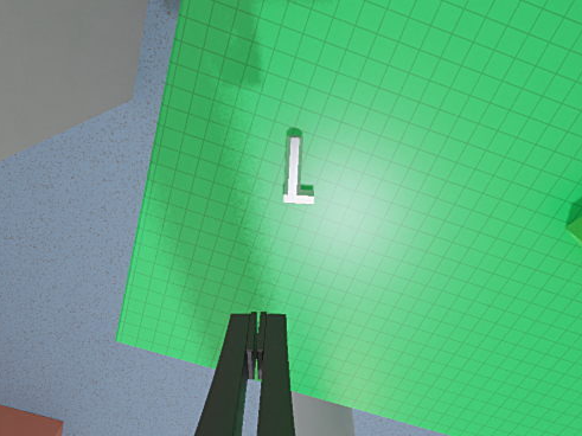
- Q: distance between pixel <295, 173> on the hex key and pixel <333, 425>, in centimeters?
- 39cm.
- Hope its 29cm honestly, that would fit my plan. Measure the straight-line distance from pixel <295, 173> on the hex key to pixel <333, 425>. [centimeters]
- 39cm.
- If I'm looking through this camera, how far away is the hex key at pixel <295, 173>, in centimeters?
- 23cm.
